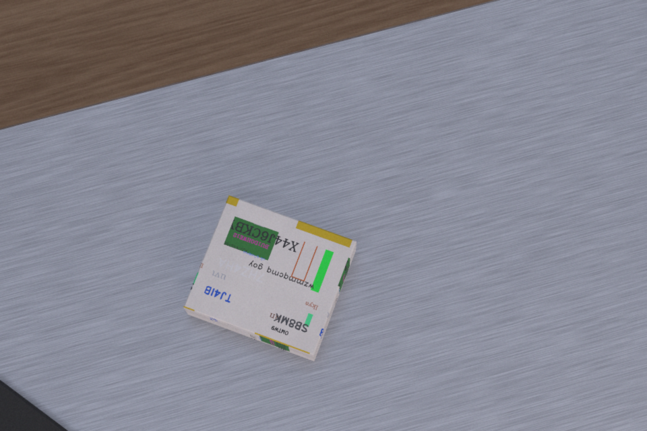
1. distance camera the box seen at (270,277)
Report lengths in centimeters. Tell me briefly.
Roughly 74.7 centimetres from the viewpoint.
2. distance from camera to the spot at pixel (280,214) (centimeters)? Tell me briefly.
Around 75.7 centimetres.
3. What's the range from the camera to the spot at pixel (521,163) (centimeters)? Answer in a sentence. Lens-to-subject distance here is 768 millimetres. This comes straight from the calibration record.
I'll go with the given 76.8 centimetres.
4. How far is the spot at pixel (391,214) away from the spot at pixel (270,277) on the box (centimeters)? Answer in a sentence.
It comes to 9.1 centimetres.
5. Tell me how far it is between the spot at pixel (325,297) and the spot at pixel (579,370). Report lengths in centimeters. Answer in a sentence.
It comes to 16.1 centimetres.
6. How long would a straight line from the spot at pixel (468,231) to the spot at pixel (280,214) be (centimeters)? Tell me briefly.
Straight line: 11.9 centimetres.
